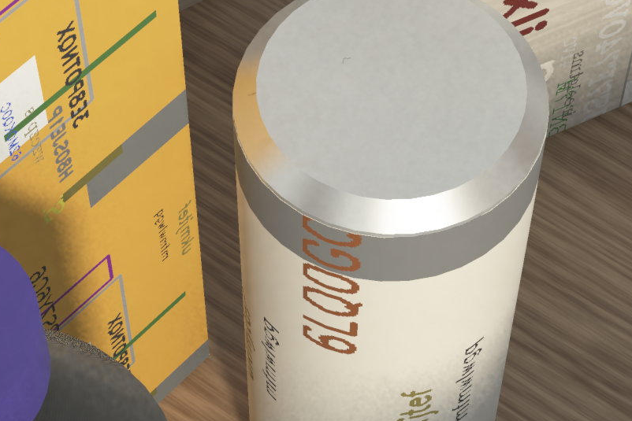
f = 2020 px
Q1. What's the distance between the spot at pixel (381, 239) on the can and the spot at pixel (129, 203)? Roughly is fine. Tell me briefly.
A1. Somewhere around 7 centimetres.

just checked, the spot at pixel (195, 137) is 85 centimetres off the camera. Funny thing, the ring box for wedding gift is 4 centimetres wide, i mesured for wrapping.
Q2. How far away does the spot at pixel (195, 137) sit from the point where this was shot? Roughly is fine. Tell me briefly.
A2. Depth: 85 centimetres.

